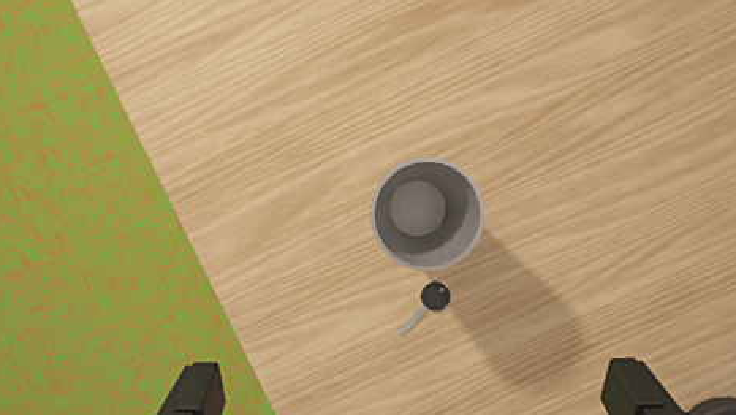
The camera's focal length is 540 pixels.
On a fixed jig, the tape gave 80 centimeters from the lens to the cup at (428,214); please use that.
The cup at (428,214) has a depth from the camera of 80 centimeters.
